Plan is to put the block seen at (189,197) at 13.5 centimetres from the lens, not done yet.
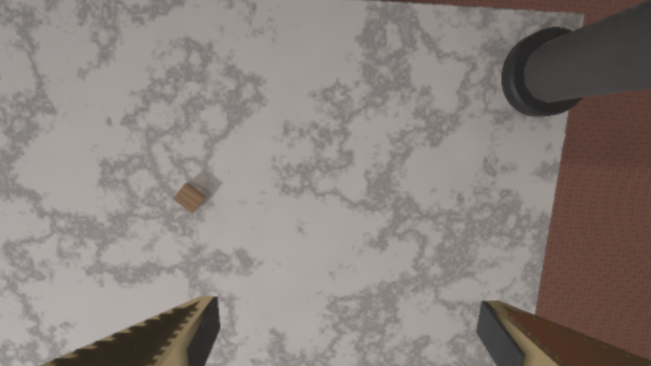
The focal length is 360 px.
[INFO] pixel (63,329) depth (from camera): 42.4 centimetres
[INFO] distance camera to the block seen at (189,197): 40.1 centimetres
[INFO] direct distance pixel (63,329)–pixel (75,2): 37.3 centimetres
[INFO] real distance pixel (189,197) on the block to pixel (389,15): 29.4 centimetres
